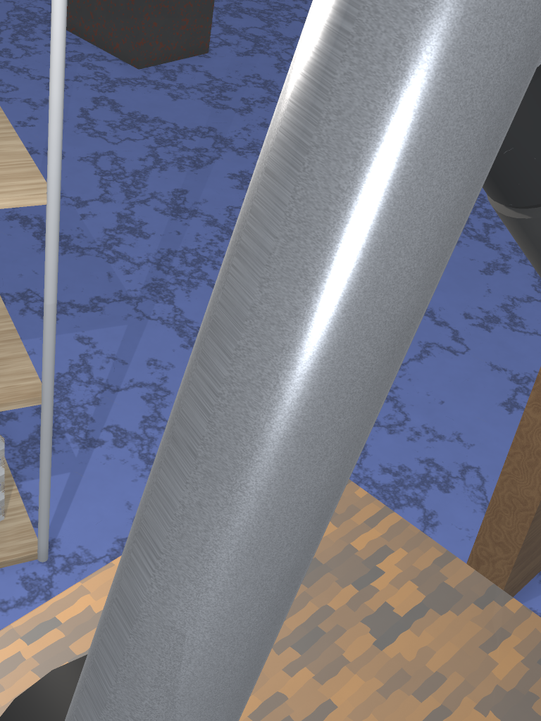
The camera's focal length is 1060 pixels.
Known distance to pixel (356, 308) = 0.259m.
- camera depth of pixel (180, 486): 0.296m.
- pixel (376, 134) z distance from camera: 0.239m.
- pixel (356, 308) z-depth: 0.259m.
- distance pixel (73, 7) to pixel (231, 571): 3.03m.
